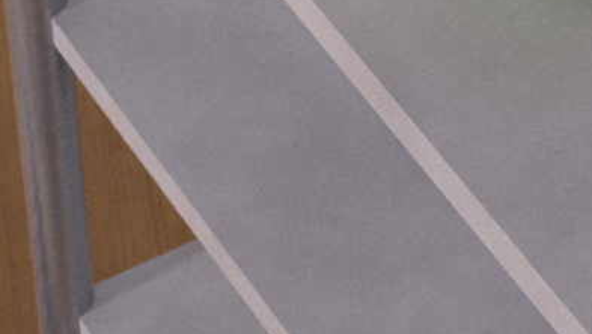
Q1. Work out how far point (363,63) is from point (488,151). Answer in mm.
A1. 37

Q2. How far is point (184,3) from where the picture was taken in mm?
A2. 908

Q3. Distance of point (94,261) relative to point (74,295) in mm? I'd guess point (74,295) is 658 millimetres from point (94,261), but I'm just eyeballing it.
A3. 1351

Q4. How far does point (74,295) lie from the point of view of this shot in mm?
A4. 997

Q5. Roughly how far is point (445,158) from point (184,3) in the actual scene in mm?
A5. 230

